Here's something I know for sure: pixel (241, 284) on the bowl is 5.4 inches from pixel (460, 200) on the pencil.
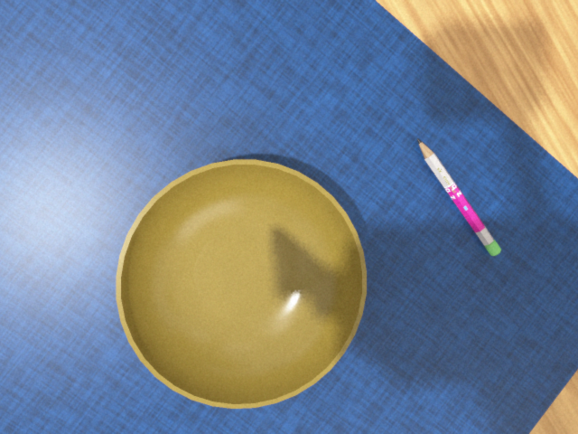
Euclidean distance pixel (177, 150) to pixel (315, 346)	5.3 inches.
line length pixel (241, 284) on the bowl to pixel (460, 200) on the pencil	5.4 inches.
